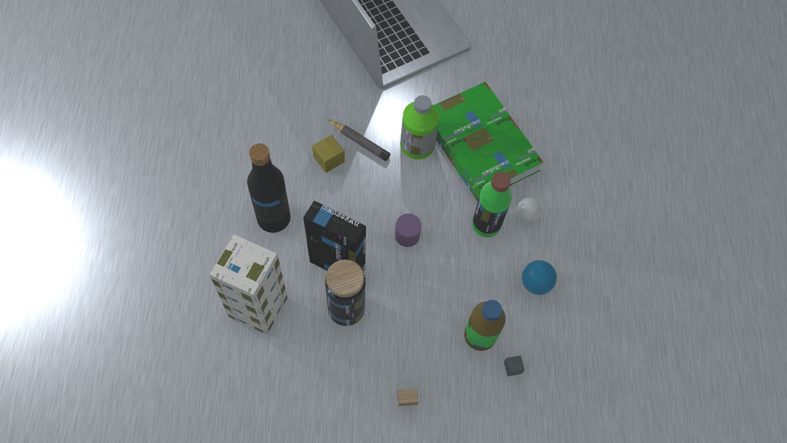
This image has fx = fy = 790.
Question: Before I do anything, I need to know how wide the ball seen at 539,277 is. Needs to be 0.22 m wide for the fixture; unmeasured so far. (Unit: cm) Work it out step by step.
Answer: Distance from the camera ≈ 133.5 cm
Edge pixels: (521, 277), (556, 277)
Apparent size = 556 - 521 = 35 px
Physical size = distance from the camera × apparent size / focal length = 133.5 × 35 / 790 = 5.9 cm
